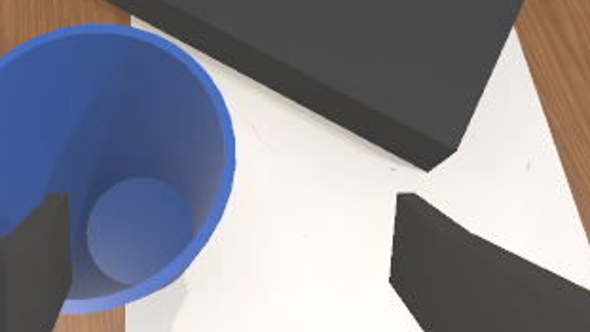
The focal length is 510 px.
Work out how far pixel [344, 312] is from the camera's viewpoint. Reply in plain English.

About 230 mm.

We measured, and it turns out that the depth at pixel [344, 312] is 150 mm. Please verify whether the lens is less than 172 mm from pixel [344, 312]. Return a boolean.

True

